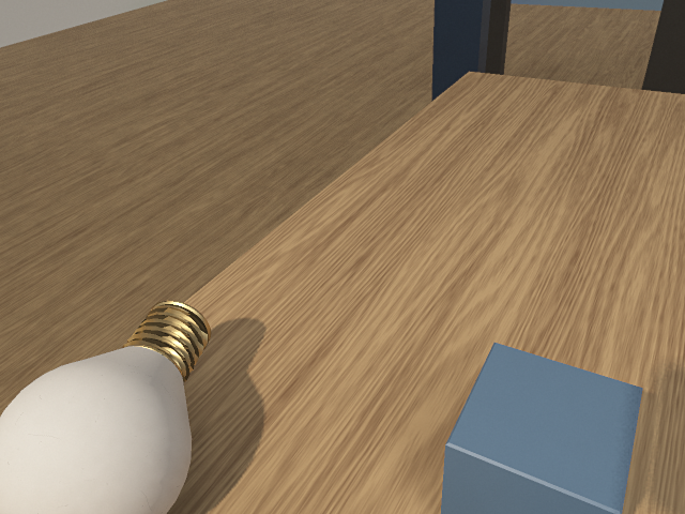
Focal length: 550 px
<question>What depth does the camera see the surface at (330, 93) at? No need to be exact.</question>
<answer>About 283cm.</answer>
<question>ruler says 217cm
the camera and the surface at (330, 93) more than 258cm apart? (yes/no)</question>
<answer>no</answer>
